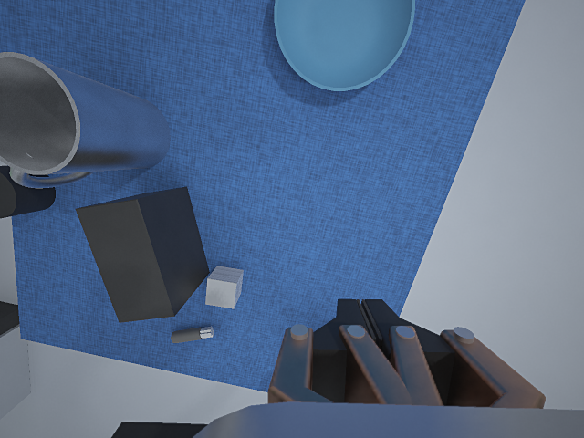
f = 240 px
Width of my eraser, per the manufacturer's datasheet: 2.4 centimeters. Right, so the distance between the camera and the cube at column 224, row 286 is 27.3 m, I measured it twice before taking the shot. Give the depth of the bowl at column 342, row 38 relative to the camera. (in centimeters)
23.4 centimeters
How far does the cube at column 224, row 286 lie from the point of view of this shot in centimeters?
I think there's been a mix-up: it looks like 27.3 centimeters, not 27.3 m.
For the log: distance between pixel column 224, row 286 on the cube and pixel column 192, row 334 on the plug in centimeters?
10.3 centimeters
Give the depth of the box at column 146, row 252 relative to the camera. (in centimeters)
20.6 centimeters
